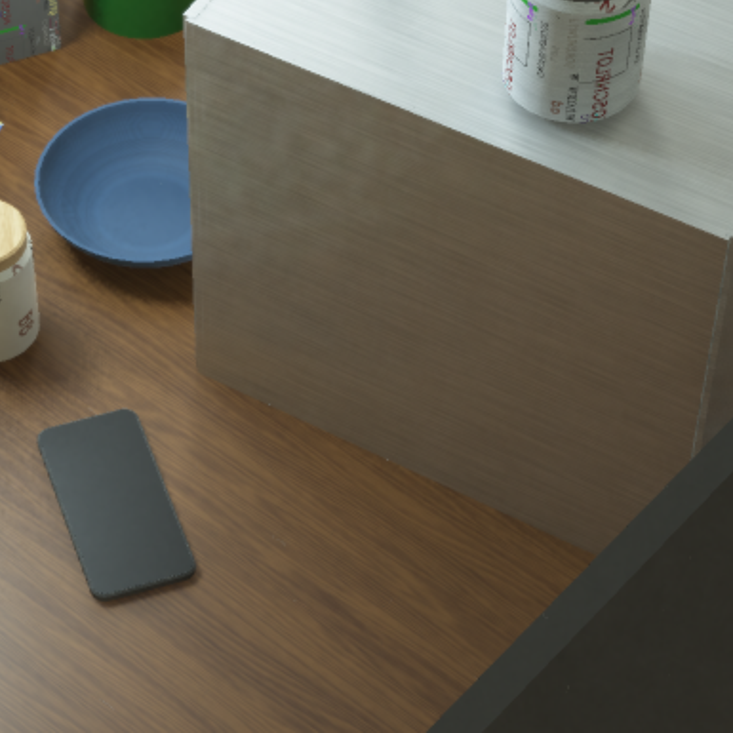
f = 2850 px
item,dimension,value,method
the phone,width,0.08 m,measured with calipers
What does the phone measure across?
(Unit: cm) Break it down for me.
Real size = 8.0 cm (given)
So the width is 8.0 cm.
